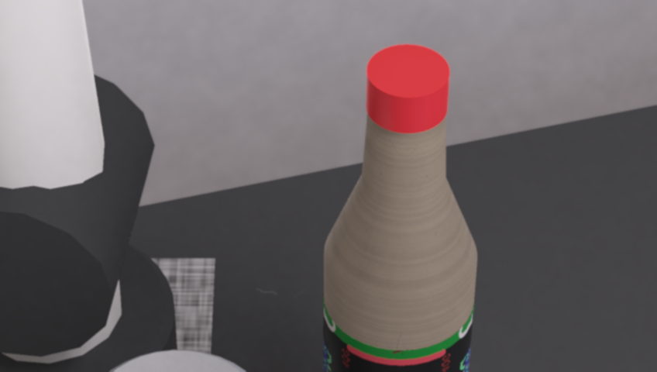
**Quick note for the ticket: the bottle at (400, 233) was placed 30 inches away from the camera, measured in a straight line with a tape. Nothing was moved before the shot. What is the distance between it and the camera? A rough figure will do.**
The camera sees the bottle at (400, 233) at a depth of 30 inches.

